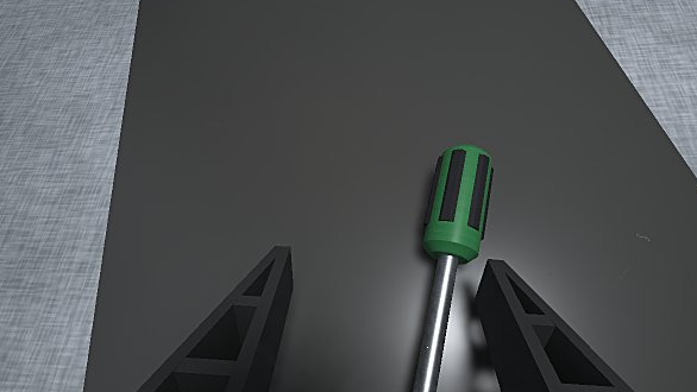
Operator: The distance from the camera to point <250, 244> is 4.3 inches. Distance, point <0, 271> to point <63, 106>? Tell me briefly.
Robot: The direct distance between point <0, 271> and point <63, 106> works out to 2.7 inches.
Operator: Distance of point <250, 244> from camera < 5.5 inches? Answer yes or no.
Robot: yes
